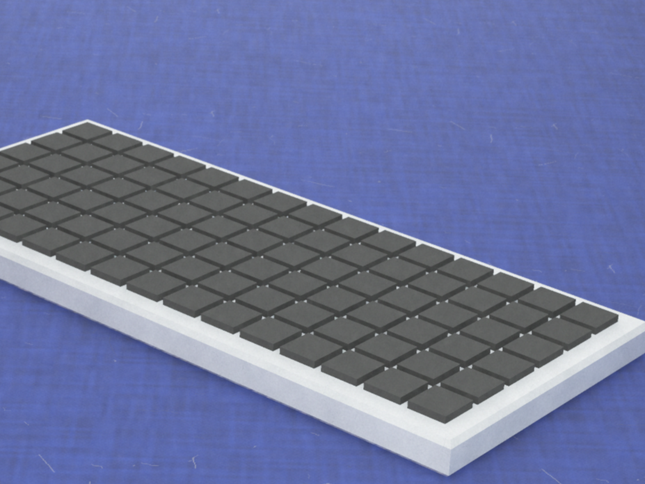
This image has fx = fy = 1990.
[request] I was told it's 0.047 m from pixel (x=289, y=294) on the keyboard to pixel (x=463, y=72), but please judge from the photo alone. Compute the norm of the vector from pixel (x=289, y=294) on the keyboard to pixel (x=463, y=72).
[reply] ~0.331 m
